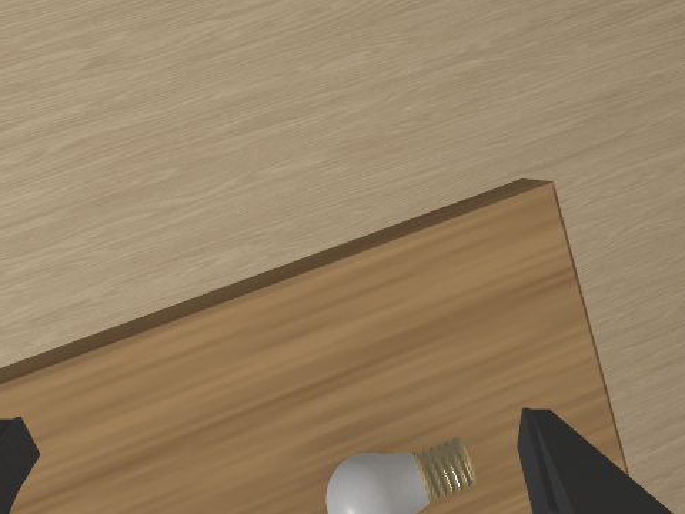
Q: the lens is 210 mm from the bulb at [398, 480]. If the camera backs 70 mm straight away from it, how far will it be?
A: That comes to 280 mm.
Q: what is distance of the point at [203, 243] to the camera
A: That's 1198 mm.
